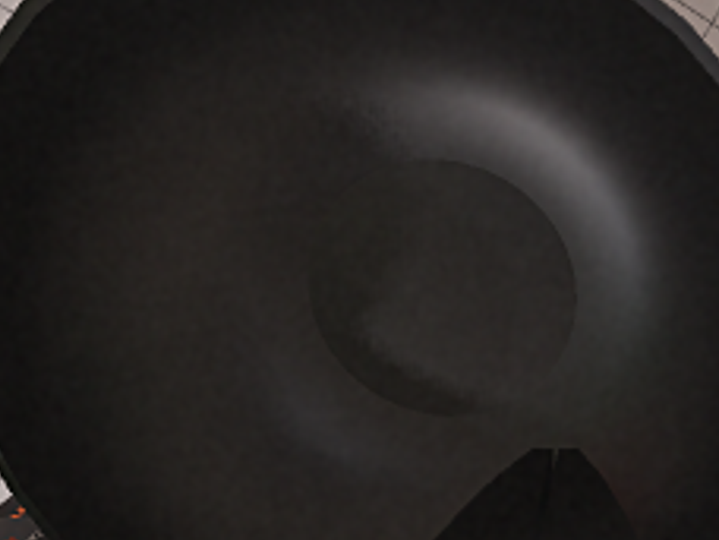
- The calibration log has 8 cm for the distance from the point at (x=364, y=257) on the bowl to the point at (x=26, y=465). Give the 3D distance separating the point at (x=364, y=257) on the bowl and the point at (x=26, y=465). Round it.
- 8 cm
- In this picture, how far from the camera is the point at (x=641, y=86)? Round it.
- 14 cm
